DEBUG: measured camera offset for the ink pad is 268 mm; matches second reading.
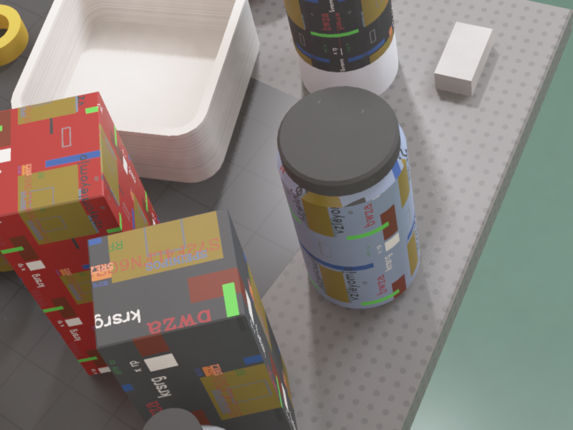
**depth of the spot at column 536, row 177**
1636 mm.

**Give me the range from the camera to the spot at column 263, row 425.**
685 mm.

